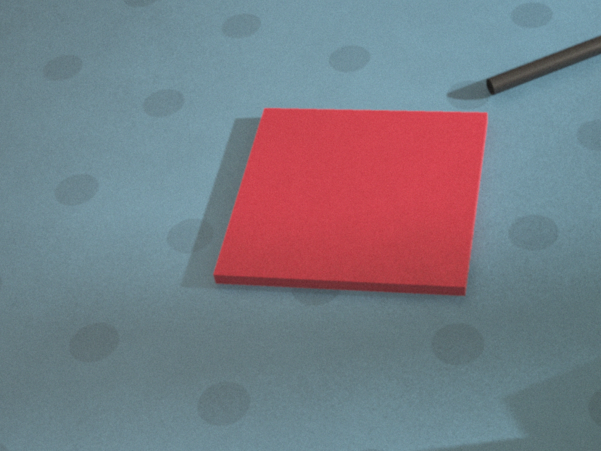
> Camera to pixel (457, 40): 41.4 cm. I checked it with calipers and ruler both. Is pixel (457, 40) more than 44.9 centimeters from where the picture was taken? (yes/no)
no
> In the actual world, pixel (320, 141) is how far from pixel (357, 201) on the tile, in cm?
It comes to 3 centimeters.
